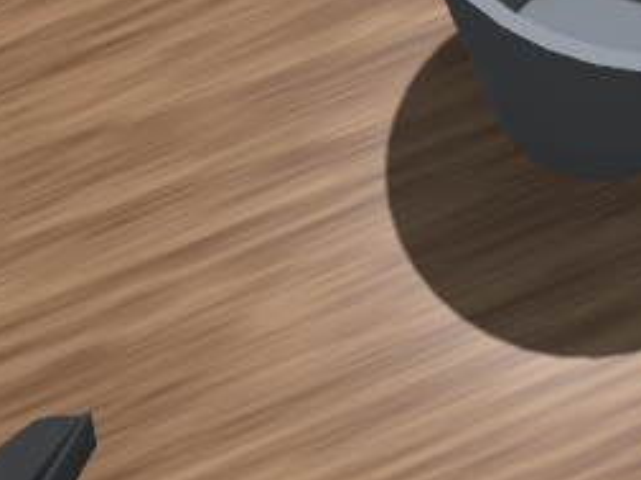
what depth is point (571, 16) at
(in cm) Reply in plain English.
About 22.7 centimeters.
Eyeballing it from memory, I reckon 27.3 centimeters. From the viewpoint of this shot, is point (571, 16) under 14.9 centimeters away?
Nope.
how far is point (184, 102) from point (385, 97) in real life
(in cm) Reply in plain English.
Roughly 5.8 centimeters.
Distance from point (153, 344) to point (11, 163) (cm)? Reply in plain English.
Estimated: 7 centimeters.
